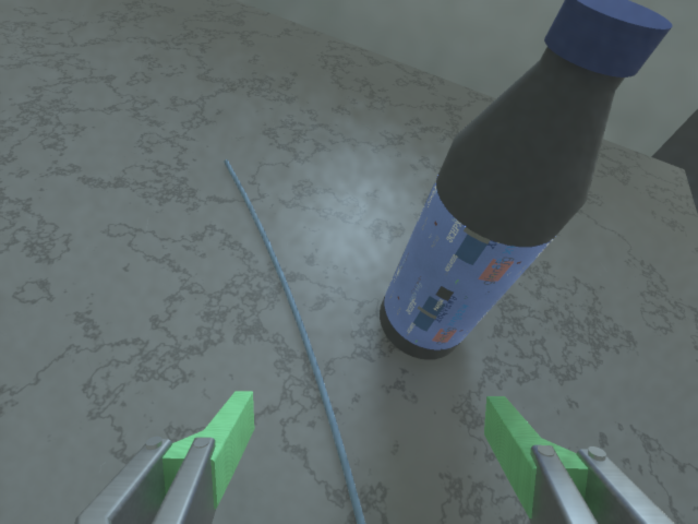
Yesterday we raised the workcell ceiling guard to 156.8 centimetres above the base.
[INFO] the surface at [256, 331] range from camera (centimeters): 22.4
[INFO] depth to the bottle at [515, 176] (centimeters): 12.9
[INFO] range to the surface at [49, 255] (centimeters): 23.3
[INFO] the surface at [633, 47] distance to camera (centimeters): 10.2
